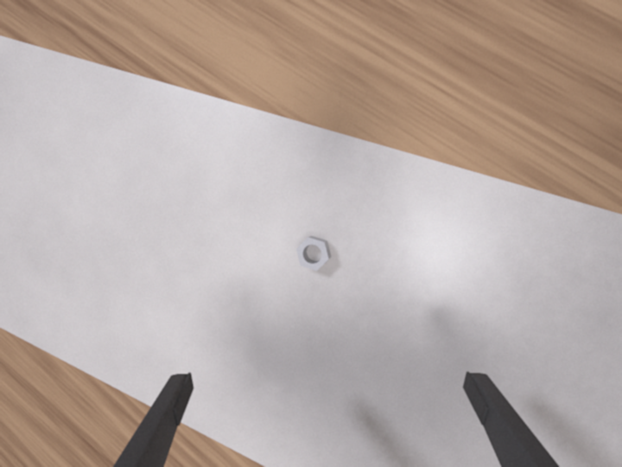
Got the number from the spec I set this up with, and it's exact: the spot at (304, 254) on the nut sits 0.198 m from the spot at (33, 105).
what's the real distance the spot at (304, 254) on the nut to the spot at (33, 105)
0.198 m

